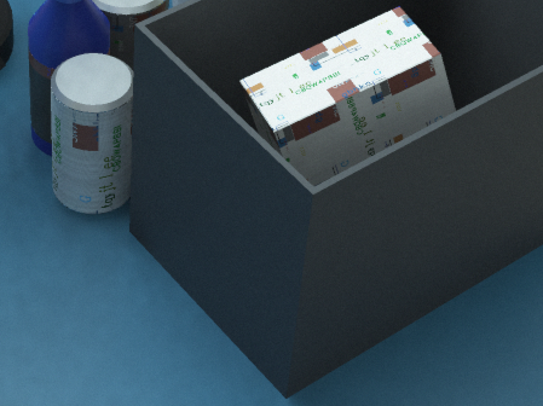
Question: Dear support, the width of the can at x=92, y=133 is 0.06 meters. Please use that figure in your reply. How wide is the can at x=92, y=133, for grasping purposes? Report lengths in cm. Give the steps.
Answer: Actual span ≈ 6.0 cm (your figure)
Answer: 6.0 cm
